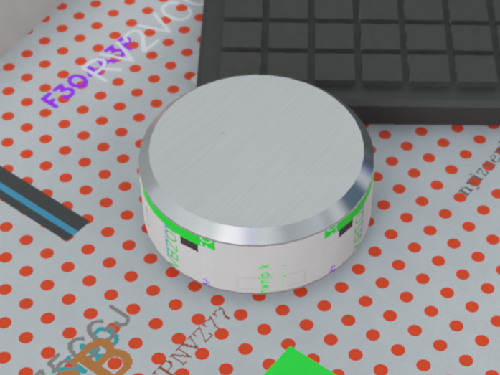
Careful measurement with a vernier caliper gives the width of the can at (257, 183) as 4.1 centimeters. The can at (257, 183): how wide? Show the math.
True size: about 4.1 cm (from the question)
Answer: 4.1 cm
